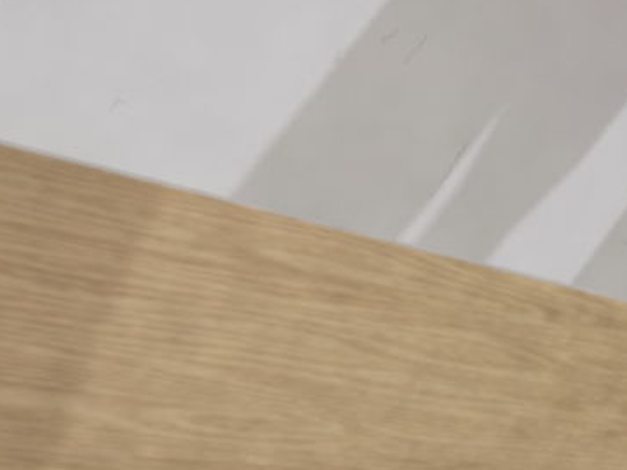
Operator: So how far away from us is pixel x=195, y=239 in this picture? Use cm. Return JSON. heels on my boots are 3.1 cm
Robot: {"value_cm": 117.2}
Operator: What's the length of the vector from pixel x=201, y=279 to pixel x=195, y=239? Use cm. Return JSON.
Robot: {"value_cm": 5.6}
